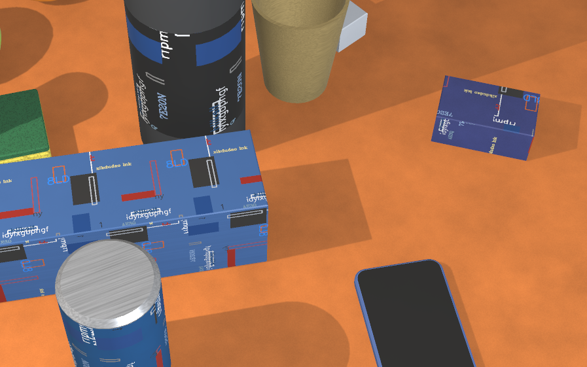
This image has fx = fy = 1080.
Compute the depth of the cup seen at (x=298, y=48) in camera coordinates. The scene depth at the cup seen at (x=298, y=48) is 863 mm.
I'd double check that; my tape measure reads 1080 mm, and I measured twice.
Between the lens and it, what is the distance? Measured from the camera, the cup seen at (x=298, y=48) is 1080 mm away.
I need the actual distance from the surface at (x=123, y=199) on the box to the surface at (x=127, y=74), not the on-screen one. A straight line from the surface at (x=123, y=199) on the box to the surface at (x=127, y=74) would be 255 mm long.
